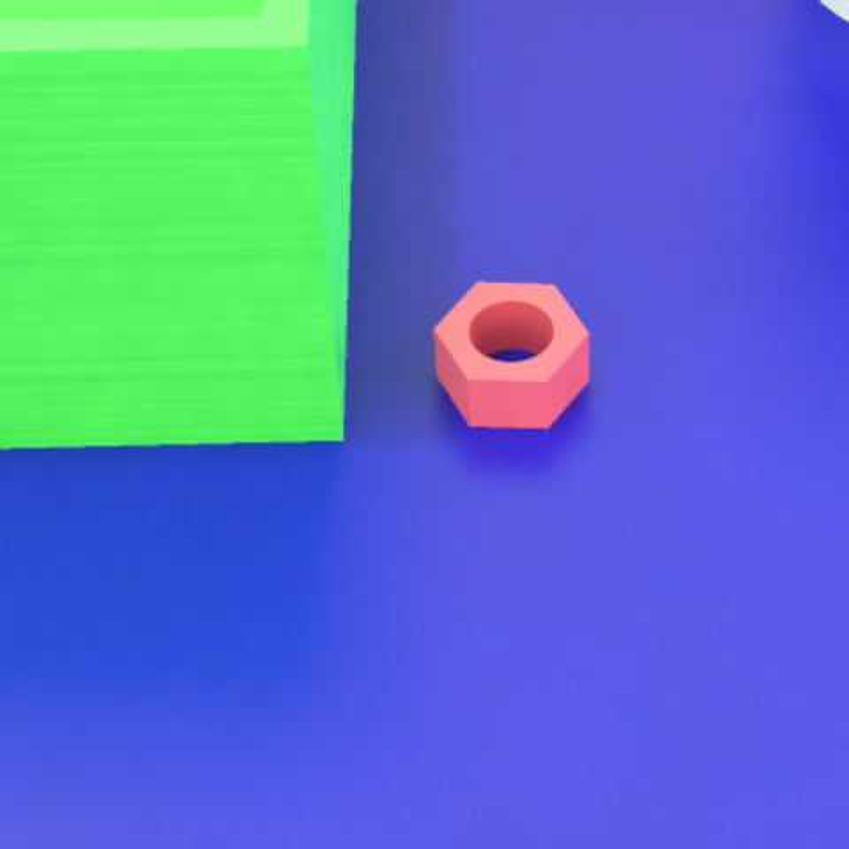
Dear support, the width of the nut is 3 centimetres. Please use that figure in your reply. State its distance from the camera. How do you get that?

Real span = 3.0 cm (as stated)
Edges: (435, 355), (588, 355)
Span in the image = 588 − 435 = 153 px
Focal length ≈ 3390 px
Distance = focal length × real span / span in the image = 3390 × 3.0 / 153 = 66.5 cm
